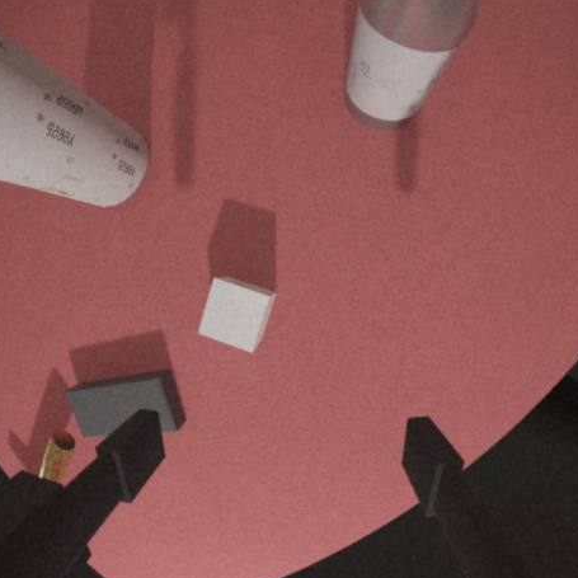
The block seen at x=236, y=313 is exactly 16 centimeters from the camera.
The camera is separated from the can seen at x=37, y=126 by 9 centimeters.
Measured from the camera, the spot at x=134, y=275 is 19 centimeters away.
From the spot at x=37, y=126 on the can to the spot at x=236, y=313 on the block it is 13 centimeters.
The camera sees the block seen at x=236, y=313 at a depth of 16 centimeters.
